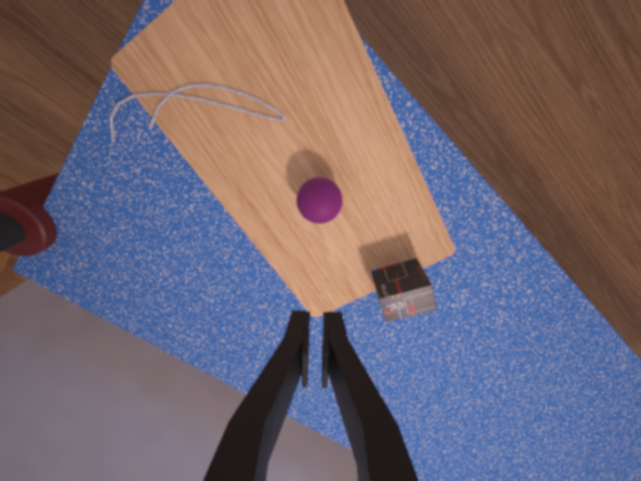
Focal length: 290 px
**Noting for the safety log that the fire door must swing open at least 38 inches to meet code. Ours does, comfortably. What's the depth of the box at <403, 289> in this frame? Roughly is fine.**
15 inches

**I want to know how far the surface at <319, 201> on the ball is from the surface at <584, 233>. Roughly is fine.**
57 inches

